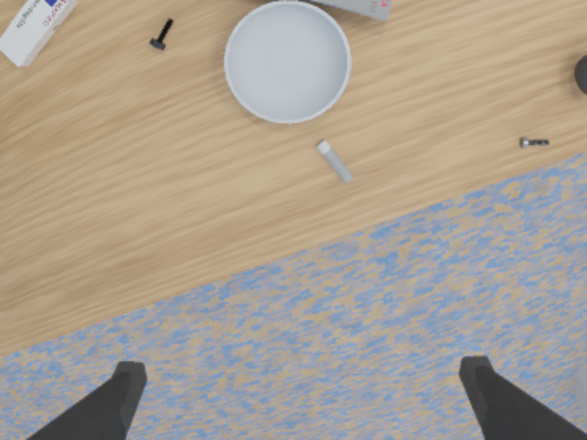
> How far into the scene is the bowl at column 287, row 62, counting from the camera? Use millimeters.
406
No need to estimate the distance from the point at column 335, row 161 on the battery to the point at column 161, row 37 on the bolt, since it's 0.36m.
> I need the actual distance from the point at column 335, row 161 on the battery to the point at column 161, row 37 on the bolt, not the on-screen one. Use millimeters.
360
